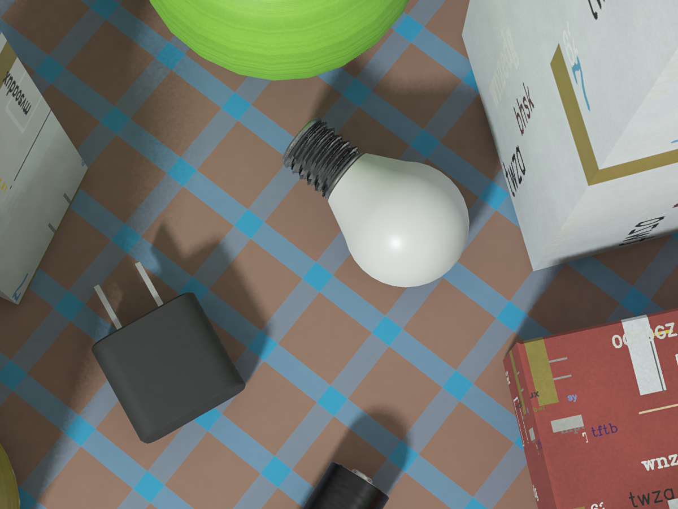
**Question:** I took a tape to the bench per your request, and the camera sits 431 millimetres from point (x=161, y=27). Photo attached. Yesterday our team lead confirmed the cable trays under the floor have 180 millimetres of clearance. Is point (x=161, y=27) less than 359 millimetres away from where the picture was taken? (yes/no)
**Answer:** no

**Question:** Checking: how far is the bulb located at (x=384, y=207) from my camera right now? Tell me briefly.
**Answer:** Depth: 386 millimetres.

